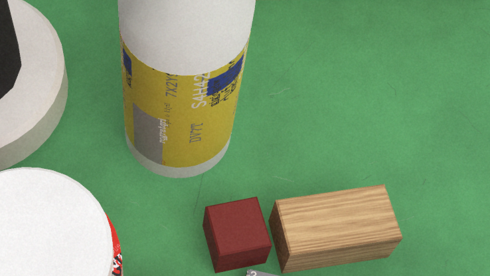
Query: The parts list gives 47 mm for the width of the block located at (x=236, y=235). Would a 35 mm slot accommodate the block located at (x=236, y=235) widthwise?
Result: no
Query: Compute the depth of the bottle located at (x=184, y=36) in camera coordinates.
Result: 495 mm
